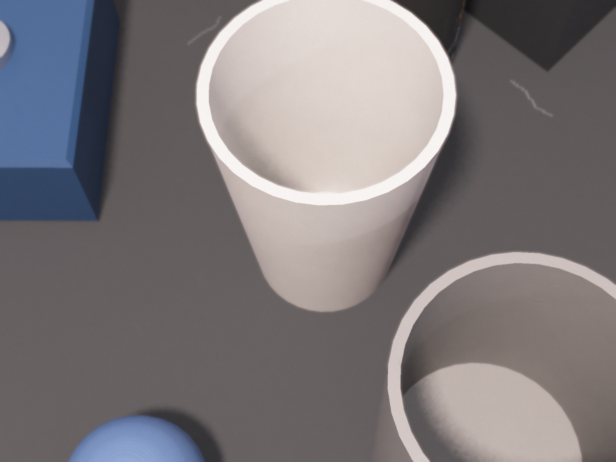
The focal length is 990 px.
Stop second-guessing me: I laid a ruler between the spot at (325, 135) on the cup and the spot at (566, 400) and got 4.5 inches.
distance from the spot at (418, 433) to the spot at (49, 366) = 4.9 inches.
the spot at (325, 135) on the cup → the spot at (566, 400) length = 4.5 inches.
